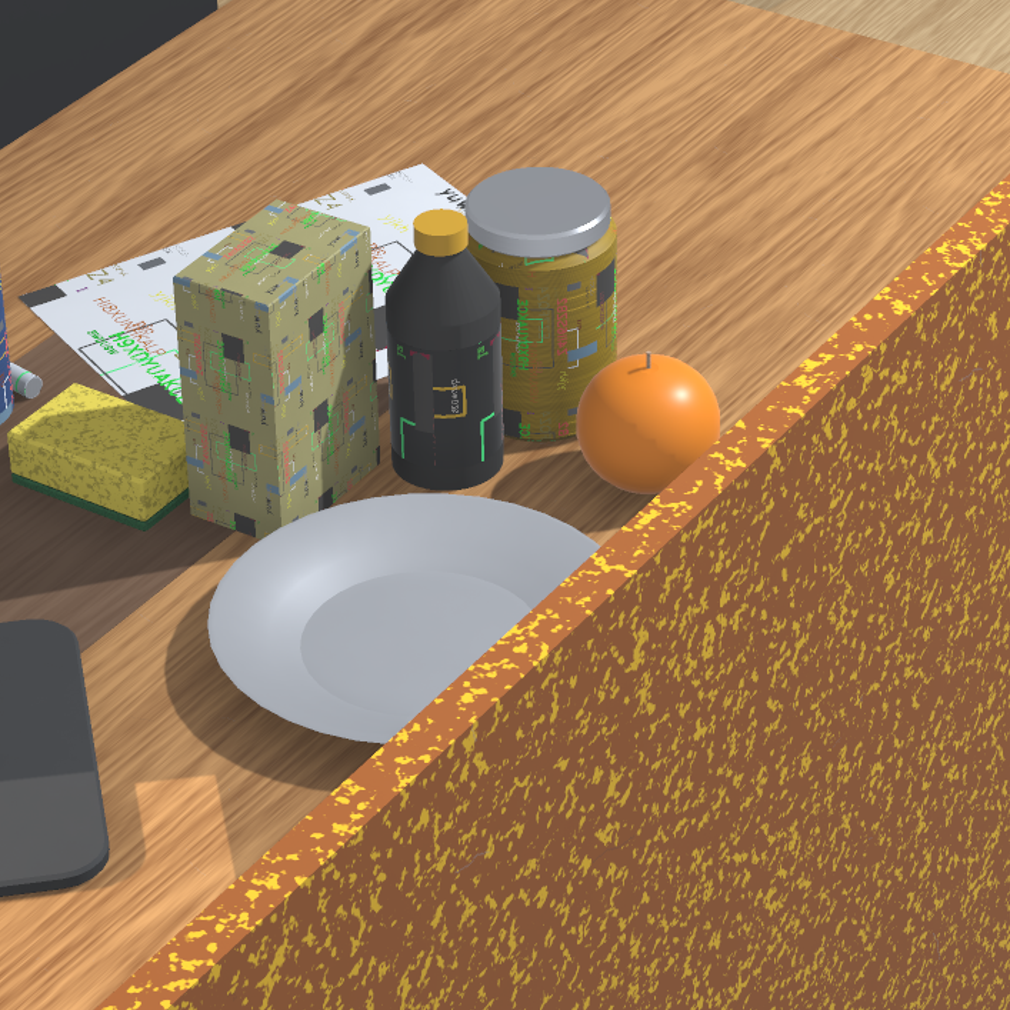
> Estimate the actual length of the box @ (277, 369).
~0.18 metres
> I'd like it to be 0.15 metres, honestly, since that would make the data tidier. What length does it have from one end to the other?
~0.18 metres
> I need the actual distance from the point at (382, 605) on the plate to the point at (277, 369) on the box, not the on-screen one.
~0.14 metres
